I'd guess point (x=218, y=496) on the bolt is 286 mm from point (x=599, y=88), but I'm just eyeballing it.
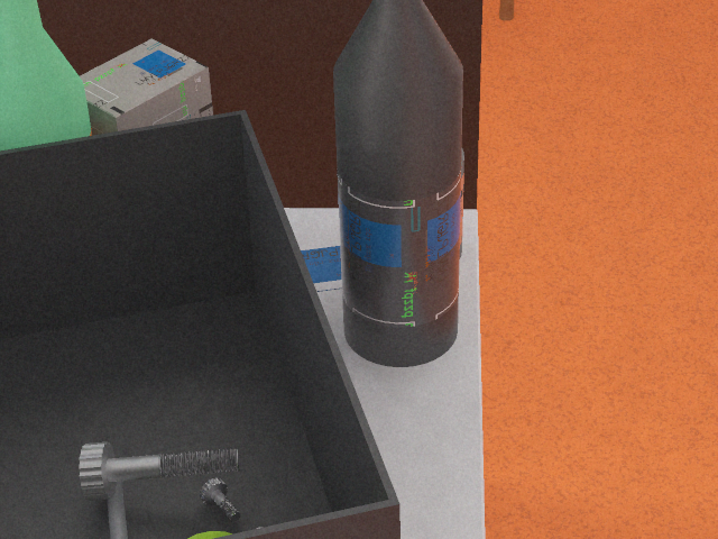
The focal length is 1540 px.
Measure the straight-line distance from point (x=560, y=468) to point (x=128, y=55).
1063 mm.
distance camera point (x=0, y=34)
1071 mm.
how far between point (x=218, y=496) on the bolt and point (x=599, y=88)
1886 mm.
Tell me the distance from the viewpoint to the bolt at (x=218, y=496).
1033 mm.
